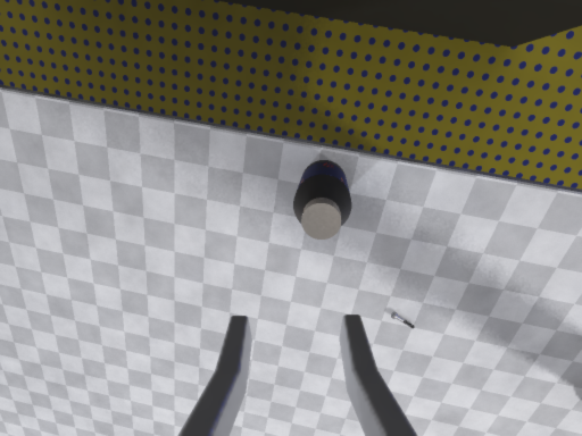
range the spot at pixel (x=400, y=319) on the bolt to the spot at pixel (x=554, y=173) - 1118mm
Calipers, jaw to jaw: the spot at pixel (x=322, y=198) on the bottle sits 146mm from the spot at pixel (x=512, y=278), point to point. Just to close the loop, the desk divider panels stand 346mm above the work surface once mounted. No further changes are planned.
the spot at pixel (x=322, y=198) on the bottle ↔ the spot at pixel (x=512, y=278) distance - 146mm
